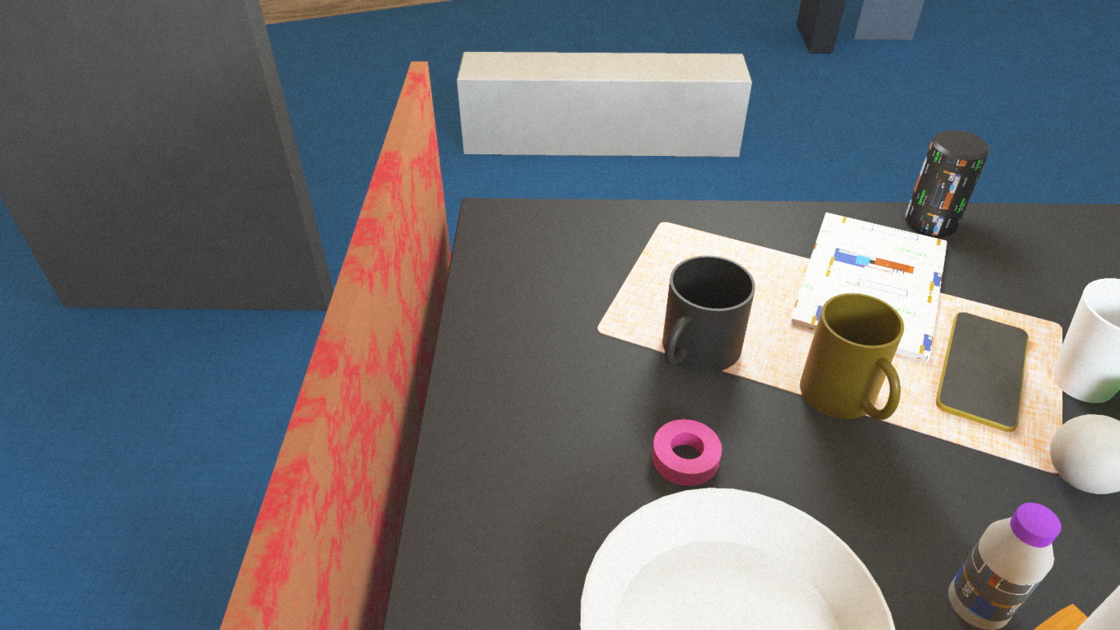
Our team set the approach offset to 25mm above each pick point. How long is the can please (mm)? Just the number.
133

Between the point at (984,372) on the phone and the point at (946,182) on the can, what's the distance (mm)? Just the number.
258

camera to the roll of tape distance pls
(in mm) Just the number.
756

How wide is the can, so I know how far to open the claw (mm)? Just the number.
66

